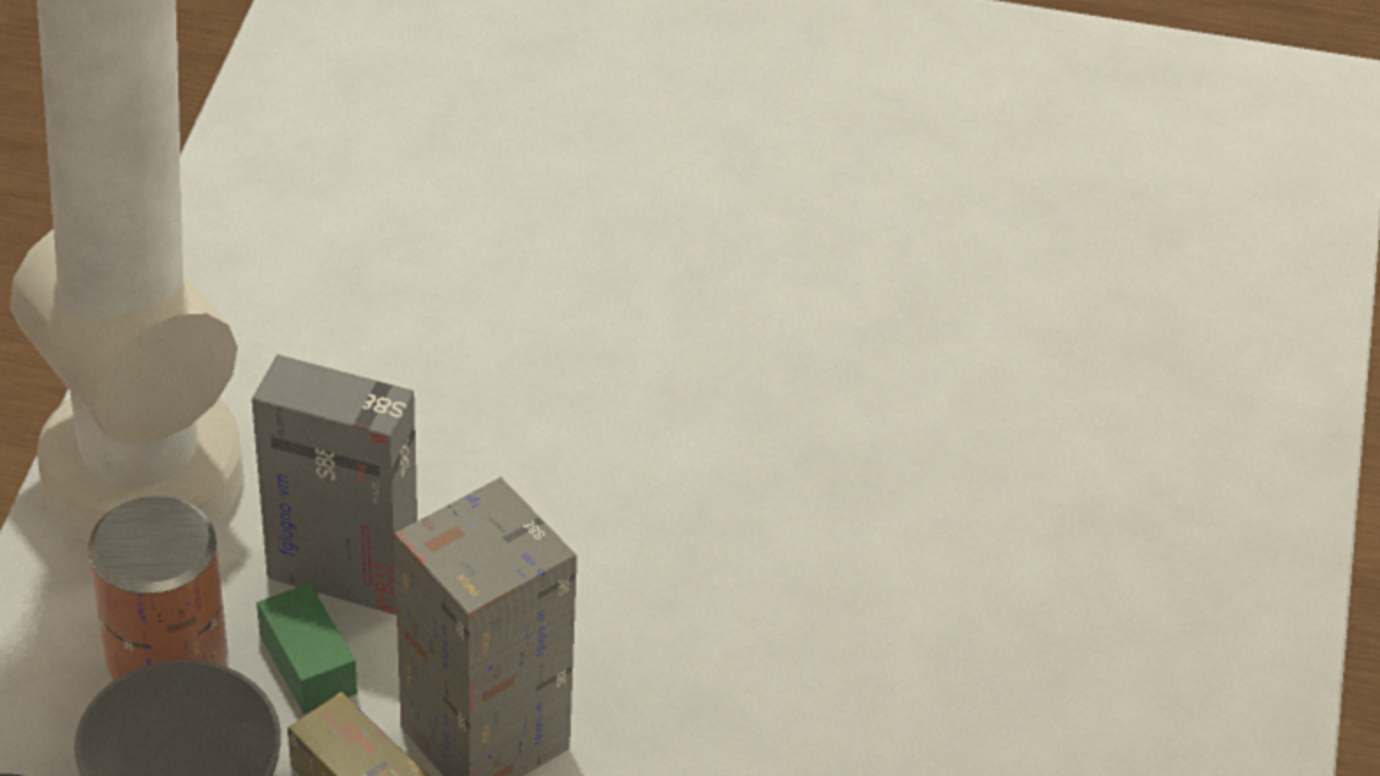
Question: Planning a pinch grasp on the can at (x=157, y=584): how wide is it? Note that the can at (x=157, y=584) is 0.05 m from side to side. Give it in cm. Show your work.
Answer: Physical size = 5.0 cm (as stated)
So the width is 5.0 cm.
